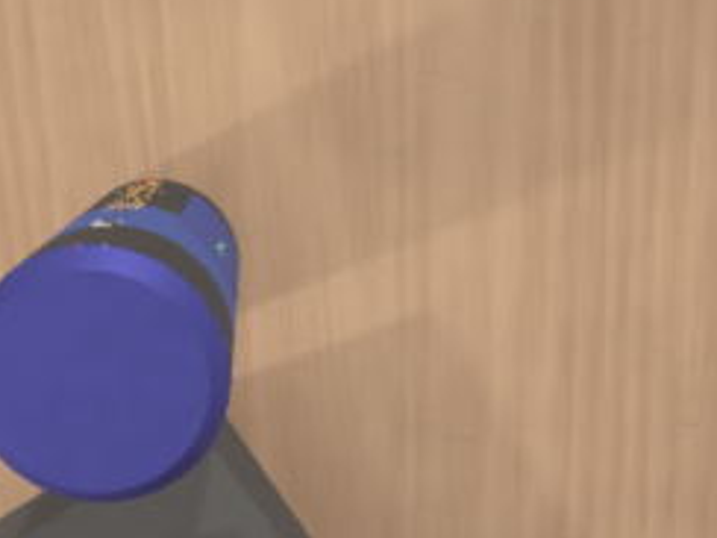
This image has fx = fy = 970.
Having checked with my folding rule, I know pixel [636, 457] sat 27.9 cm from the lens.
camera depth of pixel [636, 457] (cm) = 27.9
